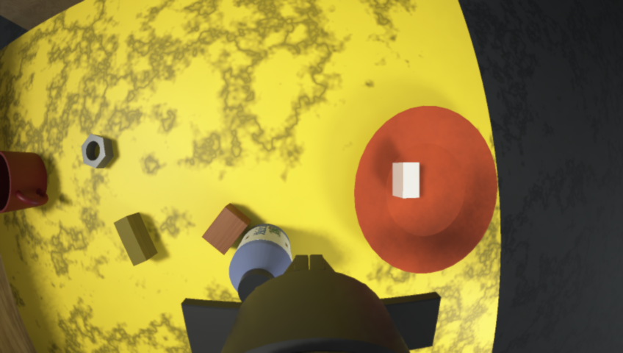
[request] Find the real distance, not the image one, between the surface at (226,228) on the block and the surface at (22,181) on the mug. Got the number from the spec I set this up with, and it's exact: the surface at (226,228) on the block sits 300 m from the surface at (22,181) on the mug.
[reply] That 300 m doesn't fit this picture. I'd estimate 299 mm.
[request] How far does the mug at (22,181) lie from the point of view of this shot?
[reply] It's roughly 236 mm from the lens.
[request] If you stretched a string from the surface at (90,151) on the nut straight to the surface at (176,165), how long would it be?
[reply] They're about 128 mm apart.
